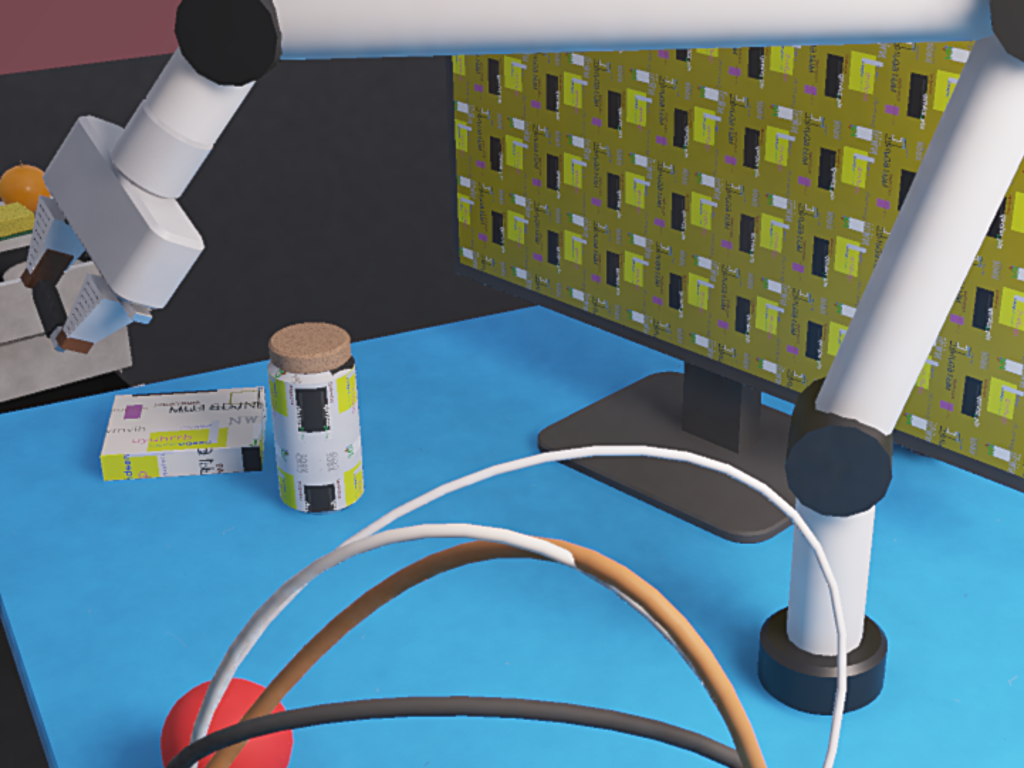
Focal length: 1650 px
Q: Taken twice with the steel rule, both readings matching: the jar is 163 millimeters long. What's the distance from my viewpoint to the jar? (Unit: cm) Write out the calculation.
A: Actual size = 16.3 cm, as given
Edge pixels: (306, 323), (325, 515)
Size in the image = √((325 − 306)² + (515 − 323)²) = 193 px
Depth = focal length × actual size ÷ size in the image = 1650 × 16.3 ÷ 193 = 139.4 cm
